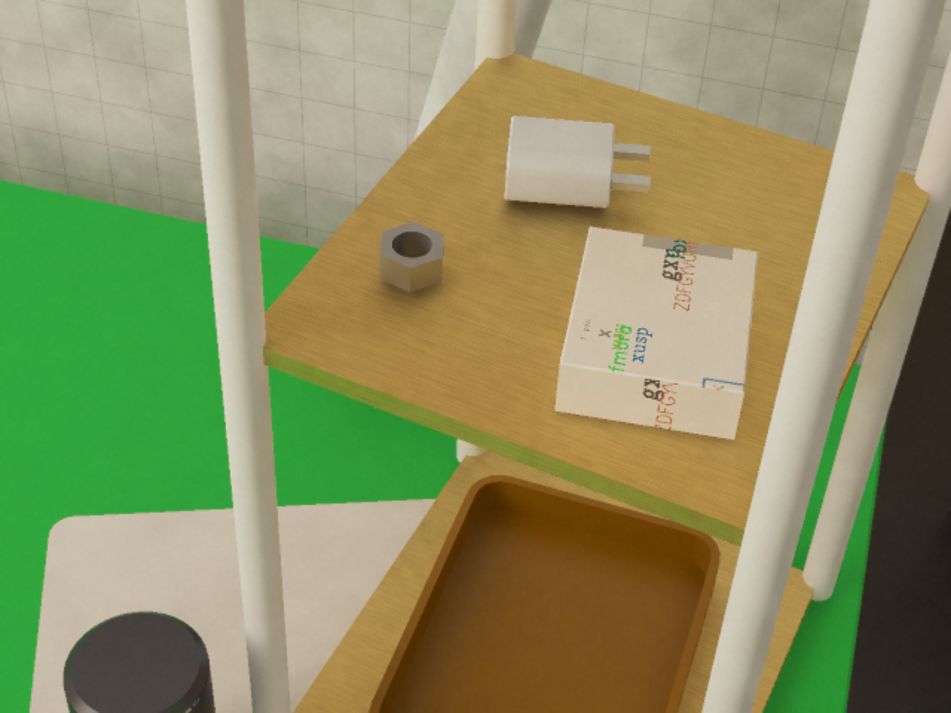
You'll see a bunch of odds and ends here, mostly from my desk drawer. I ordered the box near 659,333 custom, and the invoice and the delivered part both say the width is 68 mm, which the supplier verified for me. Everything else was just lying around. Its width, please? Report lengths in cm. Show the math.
Physical size = 6.8 cm, as given
No estimate is needed, so the answer is 6.8 cm.
